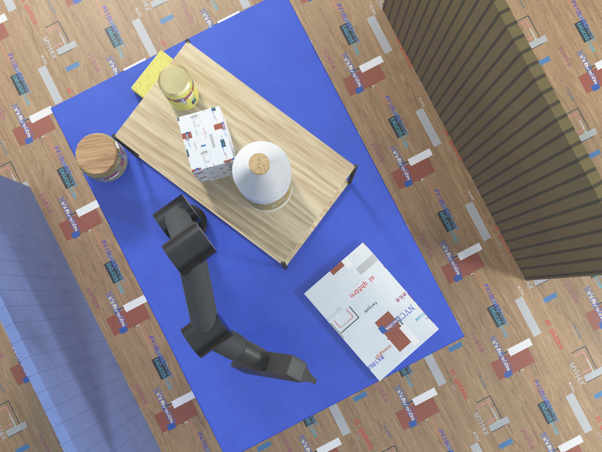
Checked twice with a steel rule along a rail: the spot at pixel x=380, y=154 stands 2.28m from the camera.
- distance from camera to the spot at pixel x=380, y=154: 2.28m.
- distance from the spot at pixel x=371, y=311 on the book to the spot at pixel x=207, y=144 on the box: 0.48m.
